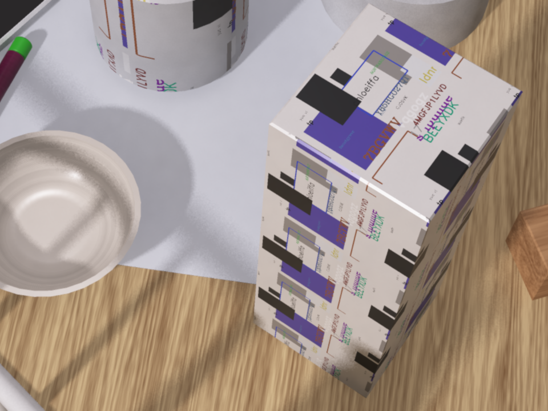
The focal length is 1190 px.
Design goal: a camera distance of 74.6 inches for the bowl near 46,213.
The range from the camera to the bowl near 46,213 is 24 inches.
